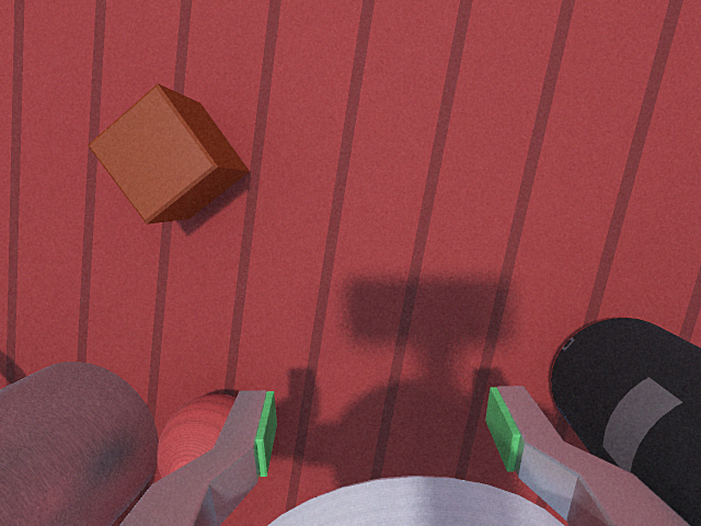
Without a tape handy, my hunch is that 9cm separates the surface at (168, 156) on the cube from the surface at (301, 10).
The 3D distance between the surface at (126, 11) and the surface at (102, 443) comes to 18cm.
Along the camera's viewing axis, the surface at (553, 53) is 17cm out.
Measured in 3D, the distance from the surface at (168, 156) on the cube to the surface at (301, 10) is 8cm.
